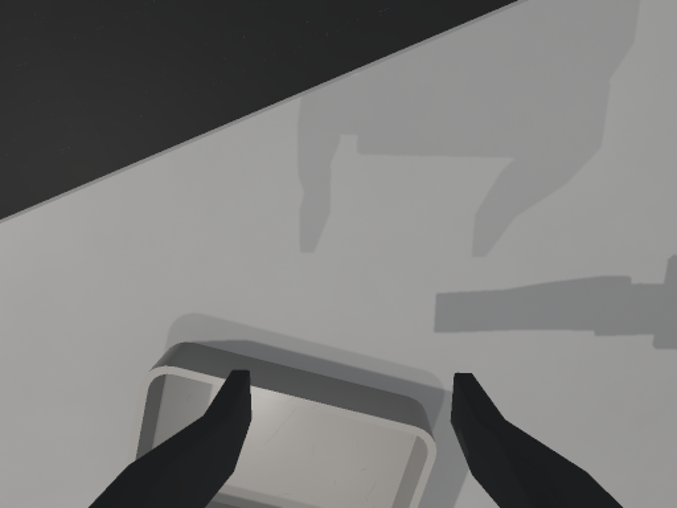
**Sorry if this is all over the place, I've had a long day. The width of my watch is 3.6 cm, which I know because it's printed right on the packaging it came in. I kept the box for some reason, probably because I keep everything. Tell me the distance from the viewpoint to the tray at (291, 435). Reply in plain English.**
Estimated at 24.8 cm.

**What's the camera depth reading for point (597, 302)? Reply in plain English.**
About 22.9 cm from the camera.

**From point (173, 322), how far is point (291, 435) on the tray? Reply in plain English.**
About 9.1 cm.

